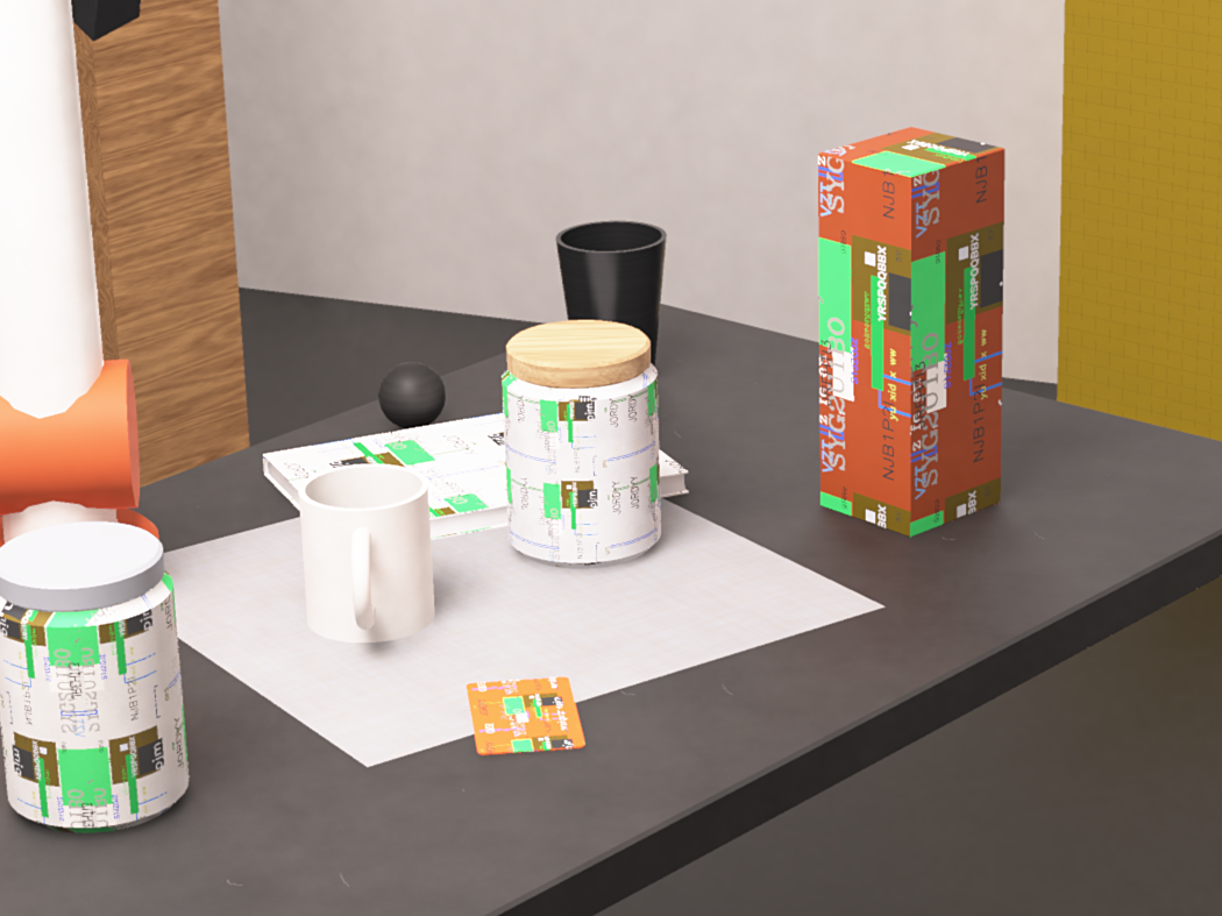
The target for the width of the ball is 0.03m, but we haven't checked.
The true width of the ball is 0.04m.
